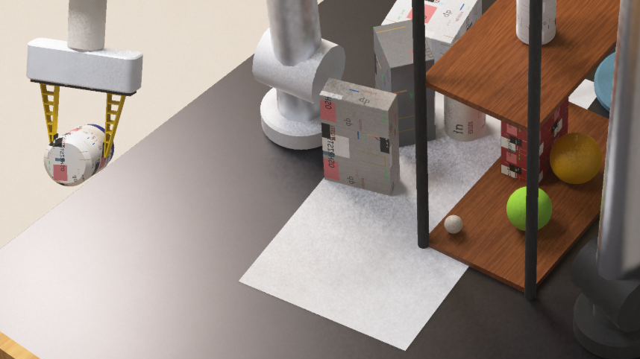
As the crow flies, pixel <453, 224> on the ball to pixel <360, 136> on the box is 0.18 meters.
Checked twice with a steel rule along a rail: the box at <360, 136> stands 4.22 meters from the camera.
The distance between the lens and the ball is 4.2 meters.
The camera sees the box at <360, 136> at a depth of 4.22 meters.
